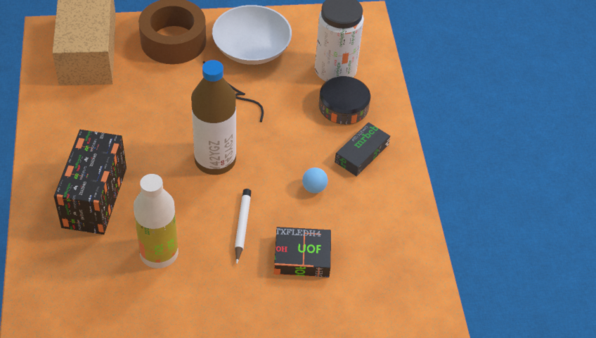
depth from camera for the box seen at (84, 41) The camera sees the box seen at (84, 41) at a depth of 1.62 meters.
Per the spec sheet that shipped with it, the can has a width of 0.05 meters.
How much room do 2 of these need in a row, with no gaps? Going by the figure you gave, it's 0.1 meters.
